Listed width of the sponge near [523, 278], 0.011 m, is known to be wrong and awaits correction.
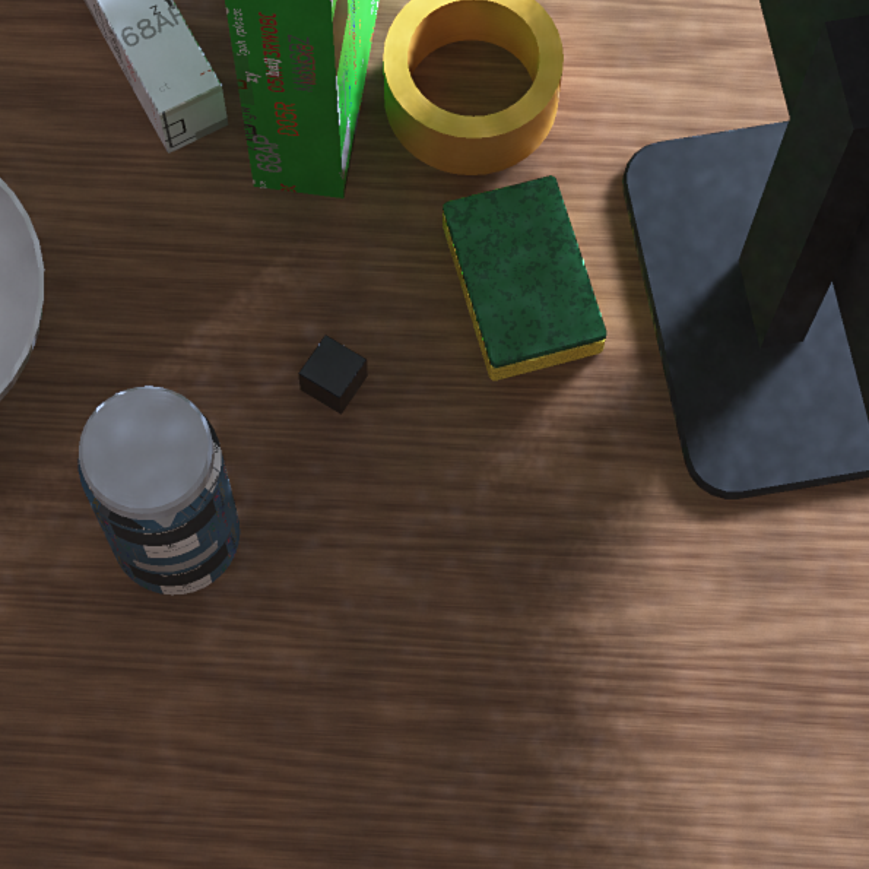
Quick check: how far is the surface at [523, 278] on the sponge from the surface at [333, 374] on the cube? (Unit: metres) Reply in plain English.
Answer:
Straight line: 0.121m.
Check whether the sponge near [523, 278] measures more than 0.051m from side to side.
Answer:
Yes
